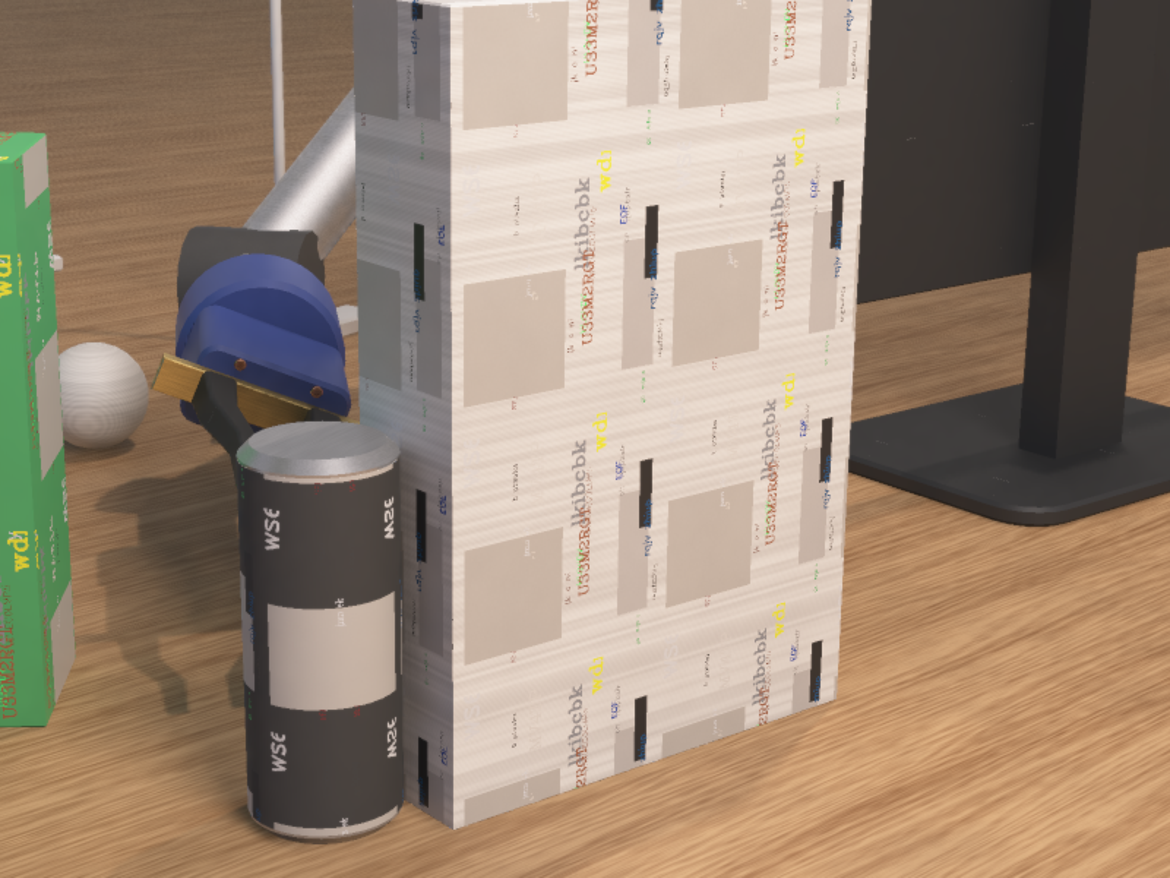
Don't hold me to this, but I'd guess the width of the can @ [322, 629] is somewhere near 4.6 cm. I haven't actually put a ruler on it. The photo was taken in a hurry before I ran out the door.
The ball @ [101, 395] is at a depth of 112.4 cm.
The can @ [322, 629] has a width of 5.2 cm.
